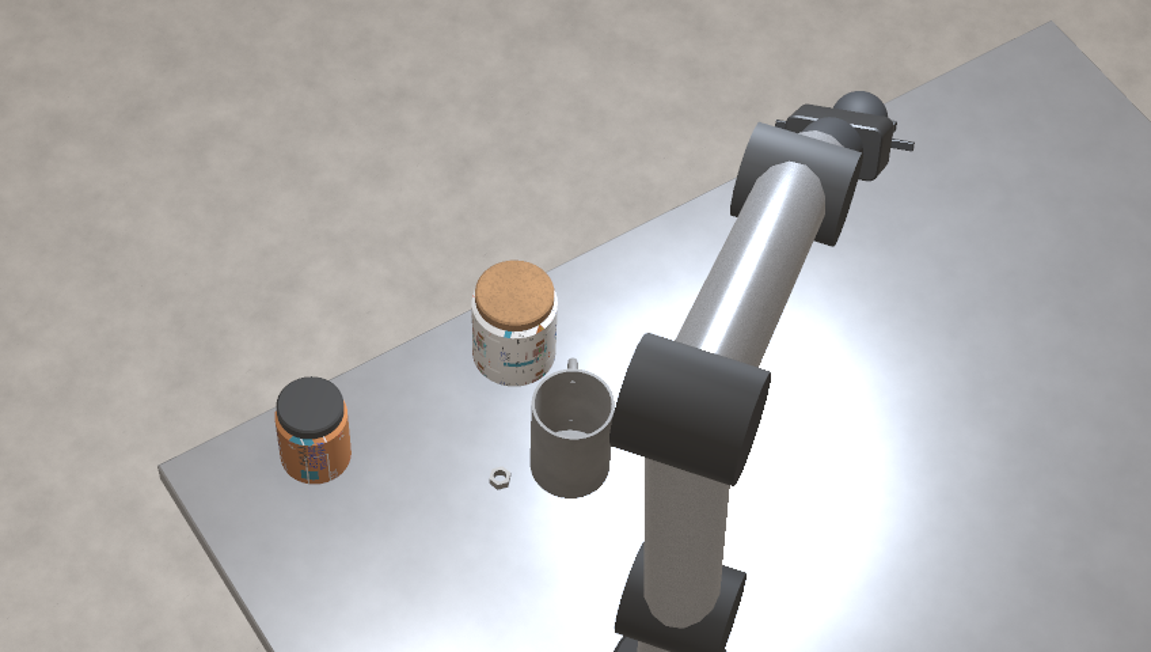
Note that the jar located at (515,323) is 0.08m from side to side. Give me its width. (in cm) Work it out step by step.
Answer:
Actual size = 8.0 cm (your figure)
So the width is 8.0 cm.
